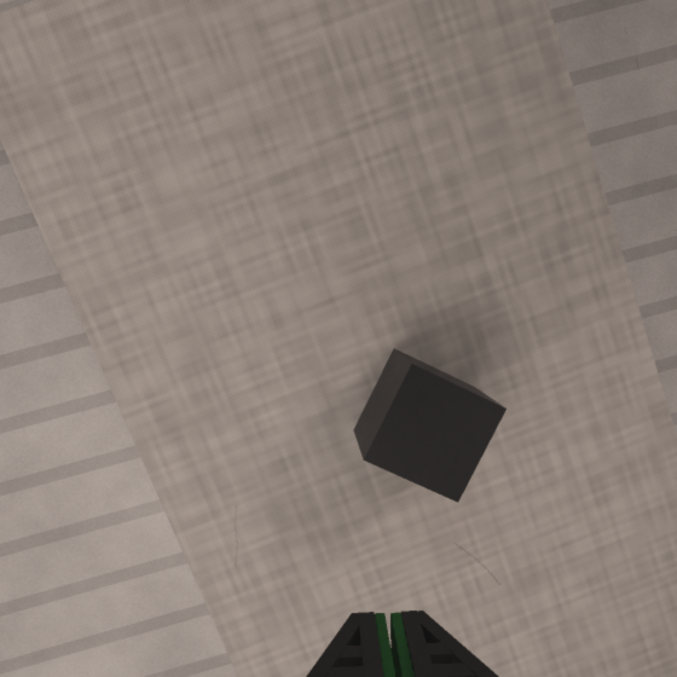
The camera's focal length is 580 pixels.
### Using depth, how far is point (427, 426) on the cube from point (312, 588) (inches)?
3.7

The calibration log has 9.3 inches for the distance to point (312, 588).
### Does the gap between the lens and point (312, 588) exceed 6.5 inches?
Yes

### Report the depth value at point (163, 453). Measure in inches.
8.9

